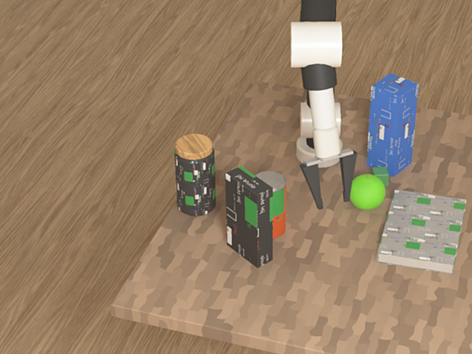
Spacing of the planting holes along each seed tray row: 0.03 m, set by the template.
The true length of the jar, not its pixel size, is 0.16 m.
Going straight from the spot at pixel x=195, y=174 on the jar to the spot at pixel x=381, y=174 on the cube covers 0.4 m.
